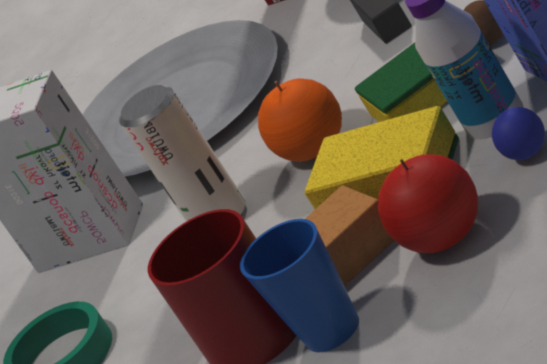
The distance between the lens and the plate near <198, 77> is 2.73m.
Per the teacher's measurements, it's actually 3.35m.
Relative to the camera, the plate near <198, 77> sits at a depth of 3.35m.
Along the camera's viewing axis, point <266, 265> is 2.8m out.
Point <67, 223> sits 3.14m from the camera.
